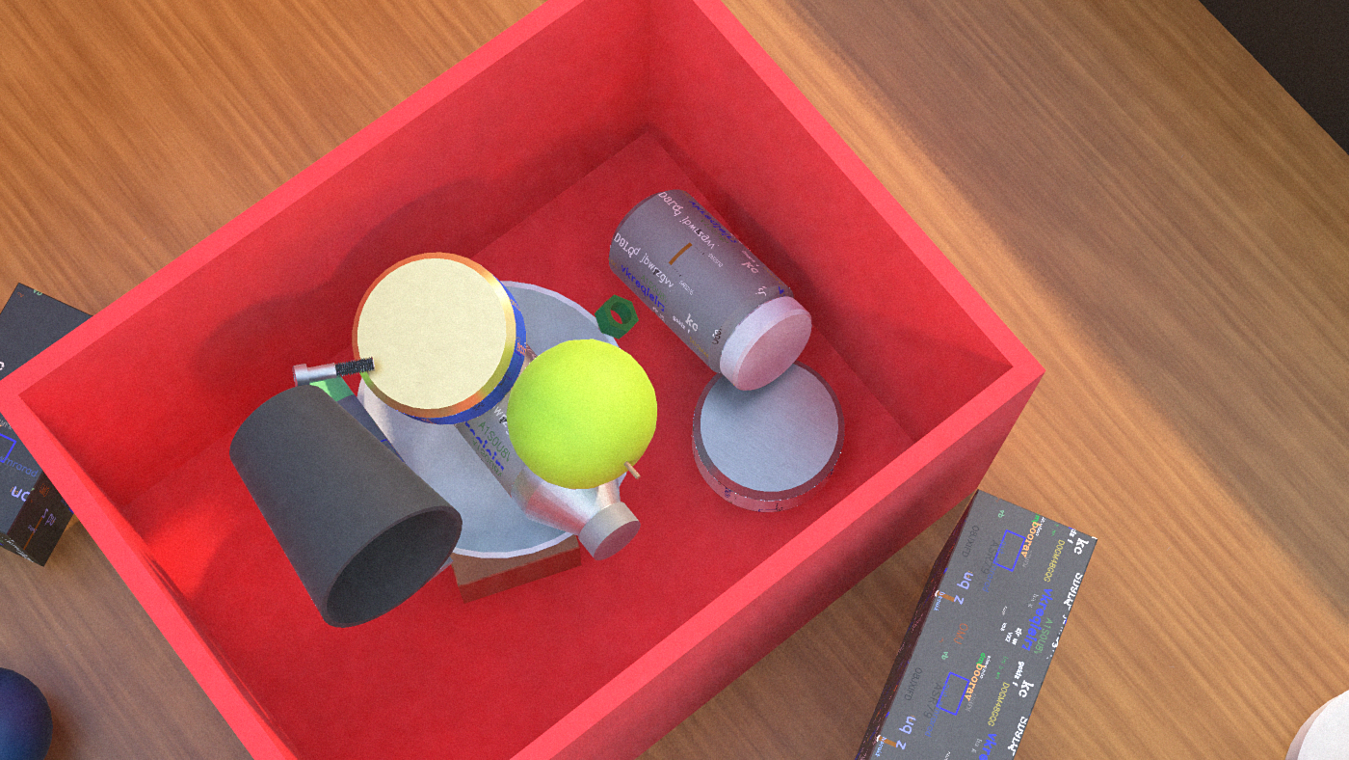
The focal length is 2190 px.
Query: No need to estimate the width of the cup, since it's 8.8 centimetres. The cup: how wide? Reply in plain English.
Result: I'll go with the given 8.8 centimetres.
